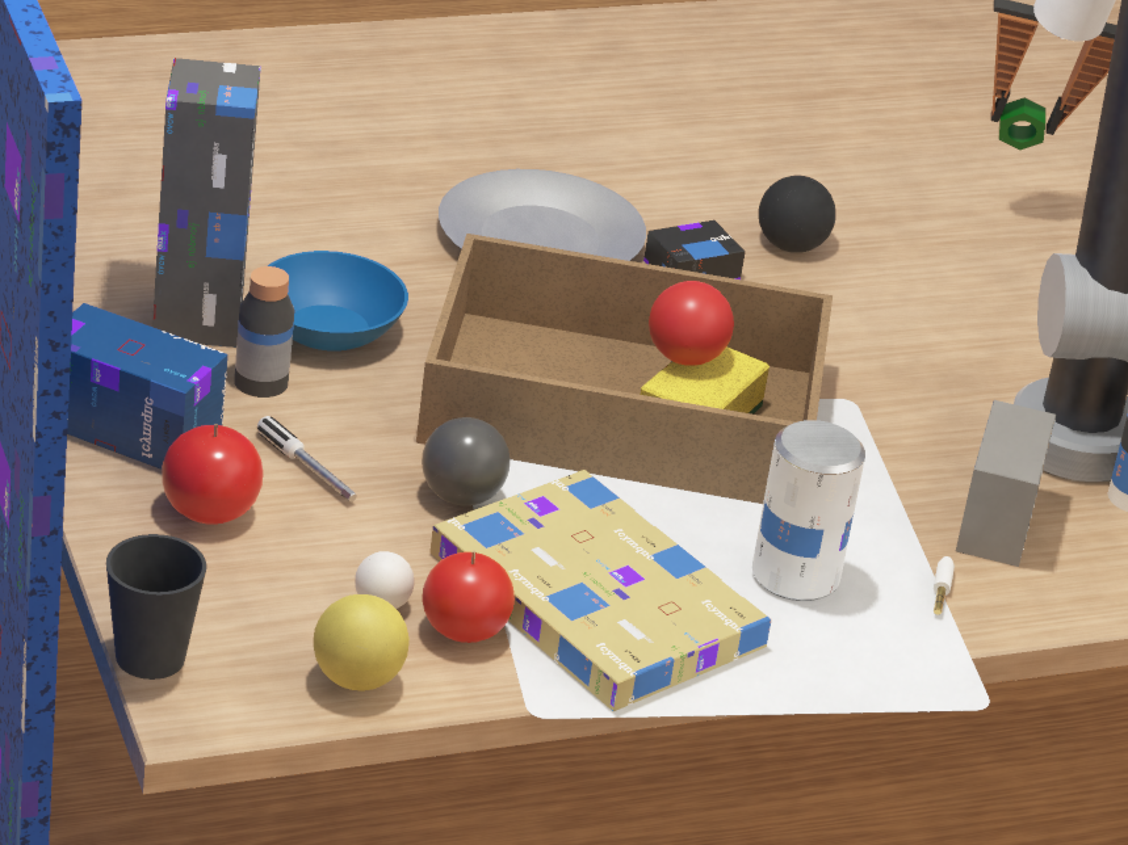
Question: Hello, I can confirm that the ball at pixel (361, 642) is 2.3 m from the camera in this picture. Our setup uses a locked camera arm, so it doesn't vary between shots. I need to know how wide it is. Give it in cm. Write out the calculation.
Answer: Depth = 230.0 cm (your figure)
Opposite edges: (313, 642), (409, 642)
Span in the image = 409 − 313 = 96 px
Focal length ≈ 3310 px
Actual span = depth × span in the image / focal length = 230.0 × 96 / 3310 = 6.7 cm
